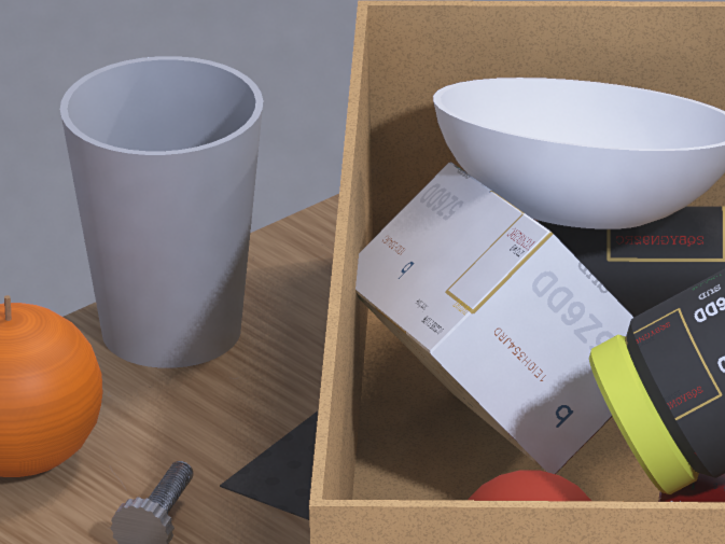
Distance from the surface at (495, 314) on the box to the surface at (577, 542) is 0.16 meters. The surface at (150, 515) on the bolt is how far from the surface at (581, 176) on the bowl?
0.22 meters

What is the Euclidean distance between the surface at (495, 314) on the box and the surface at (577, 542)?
0.16 meters

